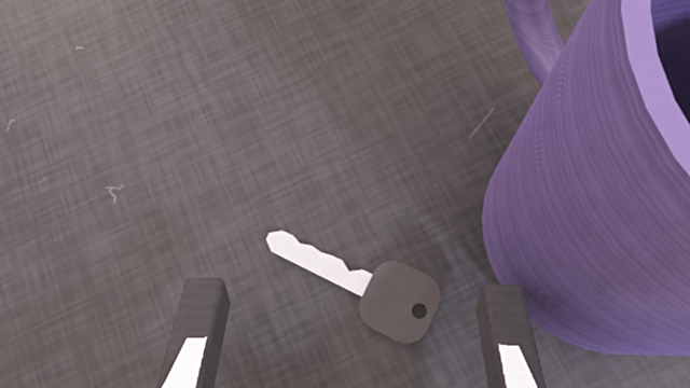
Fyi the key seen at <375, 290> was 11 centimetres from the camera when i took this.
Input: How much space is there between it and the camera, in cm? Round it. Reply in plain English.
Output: The camera is separated from the key seen at <375, 290> by 11 centimetres.
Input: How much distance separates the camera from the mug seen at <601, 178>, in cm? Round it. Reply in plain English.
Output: The distance from the camera to the mug seen at <601, 178> is 5 centimetres.
